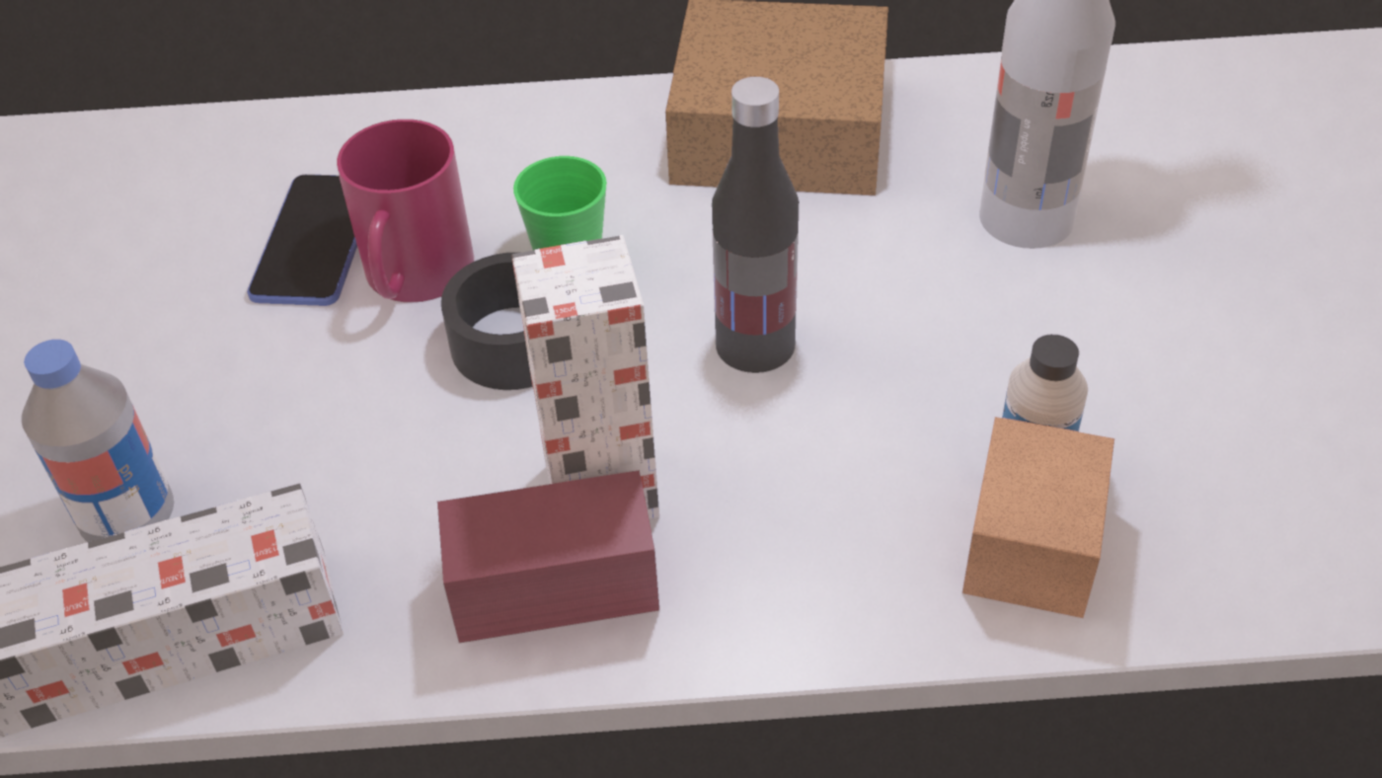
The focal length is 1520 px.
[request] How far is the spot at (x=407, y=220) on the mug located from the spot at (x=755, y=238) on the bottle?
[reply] around 27.2 cm
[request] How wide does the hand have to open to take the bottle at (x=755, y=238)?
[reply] around 5.8 cm
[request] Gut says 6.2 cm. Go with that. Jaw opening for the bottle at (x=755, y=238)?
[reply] around 5.8 cm
